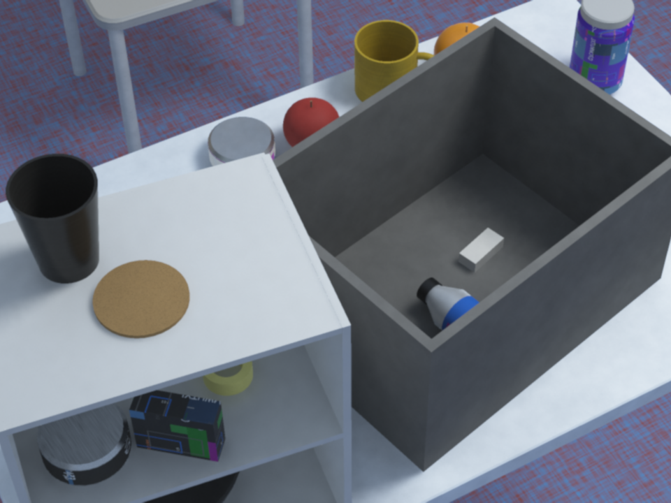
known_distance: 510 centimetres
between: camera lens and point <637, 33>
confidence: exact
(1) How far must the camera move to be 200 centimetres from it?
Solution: Going by the figure you gave, it's 310 centimetres.
